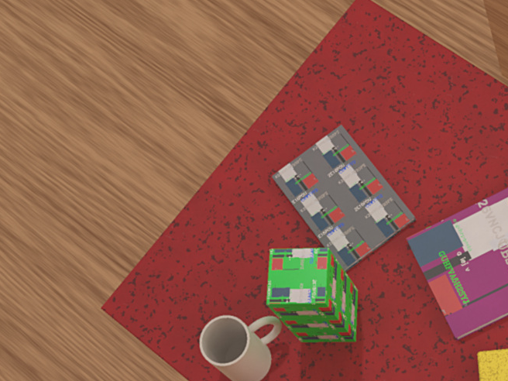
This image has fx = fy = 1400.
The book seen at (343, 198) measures 0.12 meters across.
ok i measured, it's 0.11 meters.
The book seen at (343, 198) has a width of 0.11 meters.
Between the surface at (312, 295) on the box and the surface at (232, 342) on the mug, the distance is 0.21 meters.
